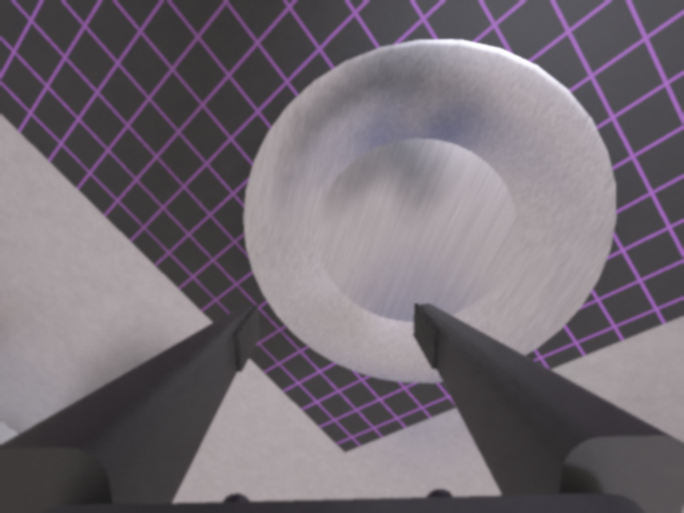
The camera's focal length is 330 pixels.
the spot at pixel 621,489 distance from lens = 6.2 cm
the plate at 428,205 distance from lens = 24.8 cm
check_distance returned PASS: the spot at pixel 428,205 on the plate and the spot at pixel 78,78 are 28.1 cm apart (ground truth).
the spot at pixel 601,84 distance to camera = 20.5 cm
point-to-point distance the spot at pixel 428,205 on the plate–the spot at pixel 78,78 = 28.1 cm
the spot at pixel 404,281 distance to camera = 27.5 cm
